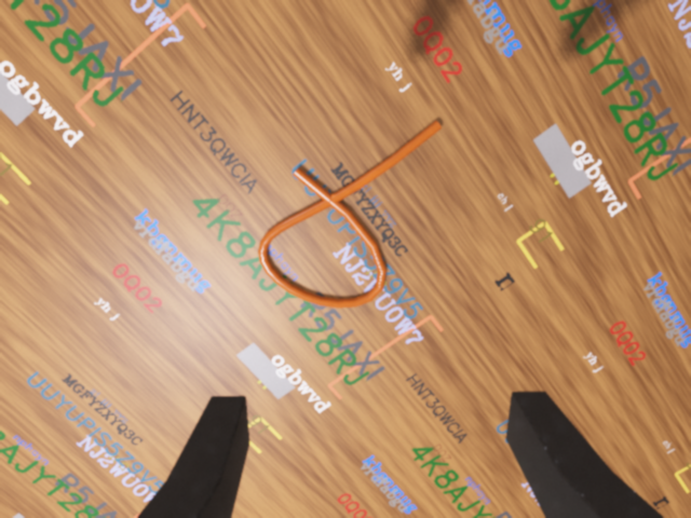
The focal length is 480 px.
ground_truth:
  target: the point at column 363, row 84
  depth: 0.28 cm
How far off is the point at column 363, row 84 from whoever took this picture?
0.28 cm can't be right. It looks like about 0.28 meters.
